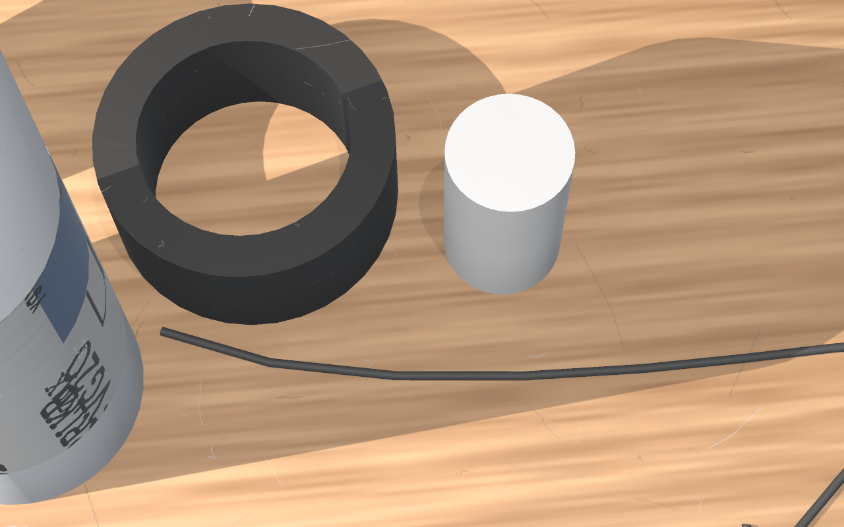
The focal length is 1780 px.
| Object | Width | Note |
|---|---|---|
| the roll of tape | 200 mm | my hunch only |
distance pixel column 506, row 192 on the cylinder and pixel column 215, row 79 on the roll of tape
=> 136 mm
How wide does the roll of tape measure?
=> 105 mm
